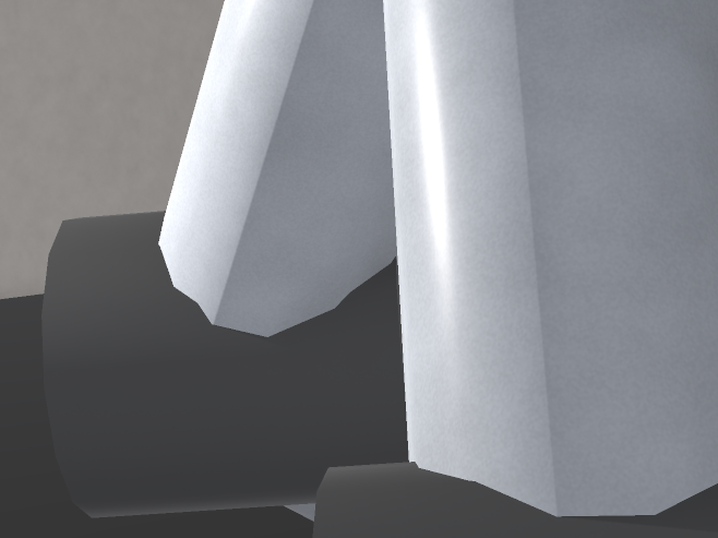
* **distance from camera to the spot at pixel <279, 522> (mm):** 1148
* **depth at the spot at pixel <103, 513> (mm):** 487
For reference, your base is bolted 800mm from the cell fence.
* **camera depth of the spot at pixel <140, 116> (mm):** 4461
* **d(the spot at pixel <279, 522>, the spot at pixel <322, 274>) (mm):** 734
